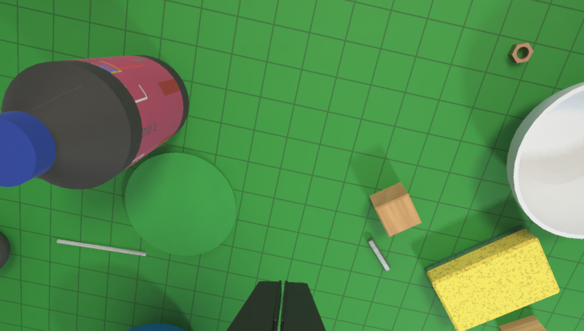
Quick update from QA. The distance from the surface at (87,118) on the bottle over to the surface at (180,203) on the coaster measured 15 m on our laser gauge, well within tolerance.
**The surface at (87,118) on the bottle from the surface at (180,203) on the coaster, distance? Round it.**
I think there's been a mix-up: it looks like 15 cm, not 15 m.

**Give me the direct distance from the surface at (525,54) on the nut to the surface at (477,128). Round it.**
6 cm

